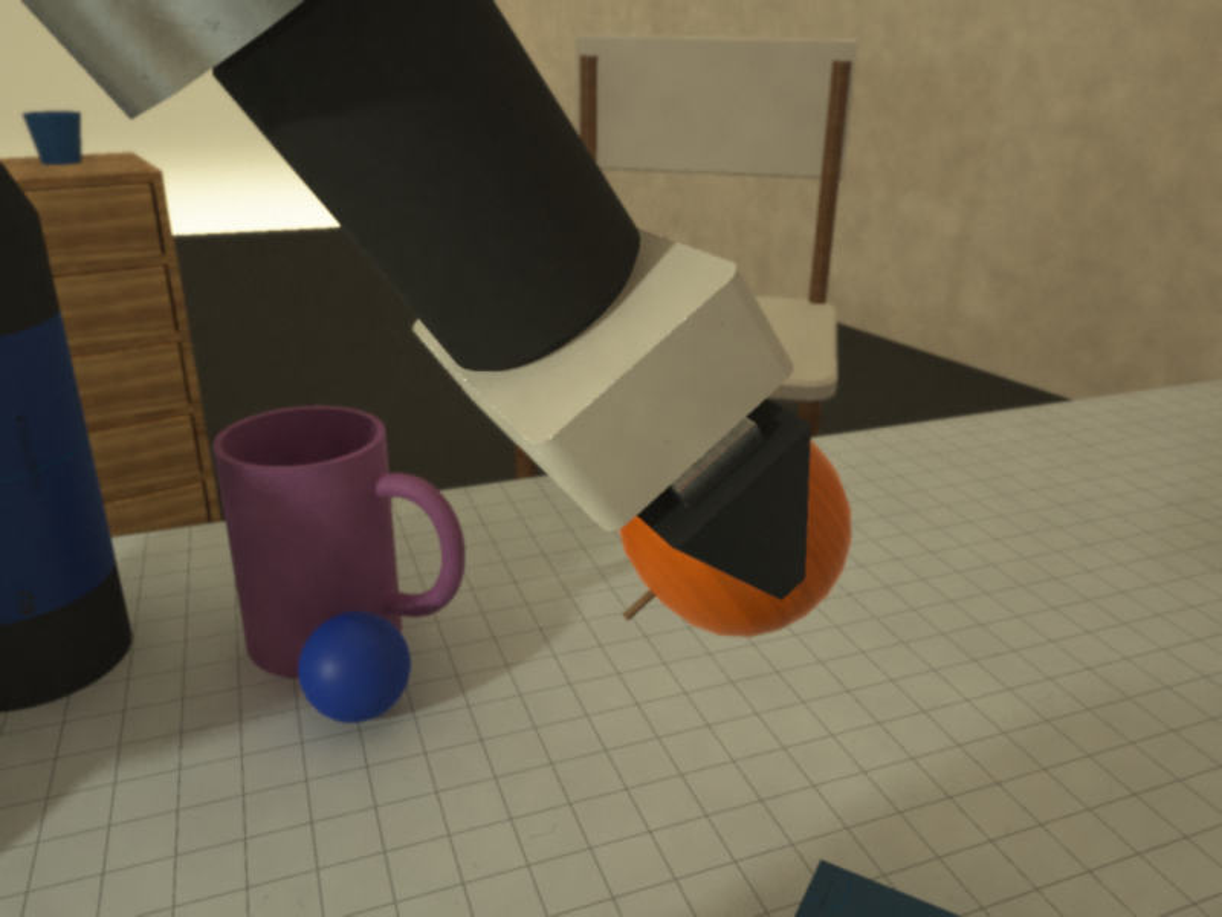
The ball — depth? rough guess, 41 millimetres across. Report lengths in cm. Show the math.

True size: about 4.1 cm
Edges: (298, 667), (410, 667)
Size in pixels = 410 - 298 = 112 px
Focal length: about 960 px
Depth = focal length * true size / size in pixels = 960 * 4.1 / 112 = 35.1 cm
